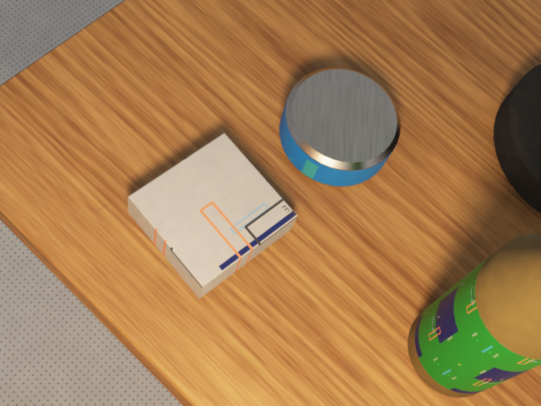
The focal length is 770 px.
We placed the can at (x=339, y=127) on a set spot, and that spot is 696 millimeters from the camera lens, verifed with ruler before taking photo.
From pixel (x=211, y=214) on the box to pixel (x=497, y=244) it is 276 millimeters.
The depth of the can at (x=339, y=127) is 696 millimeters.
